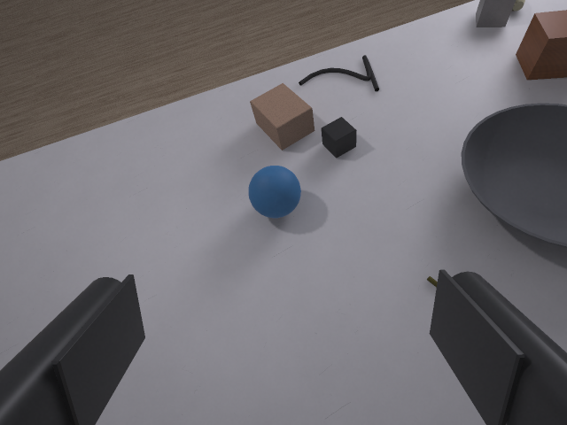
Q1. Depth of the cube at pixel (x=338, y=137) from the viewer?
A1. 37.9 centimetres

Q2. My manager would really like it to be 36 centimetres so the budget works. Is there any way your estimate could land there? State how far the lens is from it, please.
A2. 37.9 centimetres

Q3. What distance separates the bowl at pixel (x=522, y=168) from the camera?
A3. 34.8 centimetres

